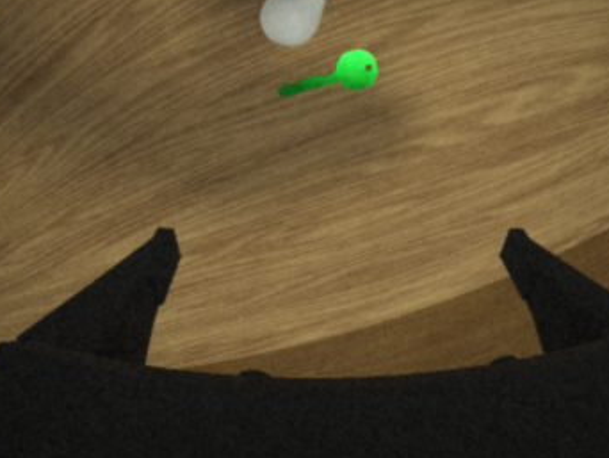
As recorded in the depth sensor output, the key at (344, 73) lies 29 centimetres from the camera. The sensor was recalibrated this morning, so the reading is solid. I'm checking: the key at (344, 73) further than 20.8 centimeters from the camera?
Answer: Yes
